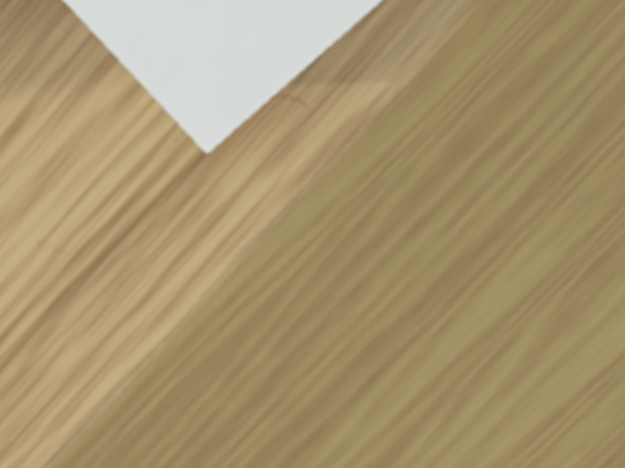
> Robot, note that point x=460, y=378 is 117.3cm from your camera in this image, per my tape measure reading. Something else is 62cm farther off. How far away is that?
179.3cm
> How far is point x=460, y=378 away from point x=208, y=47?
roughly 103.9cm
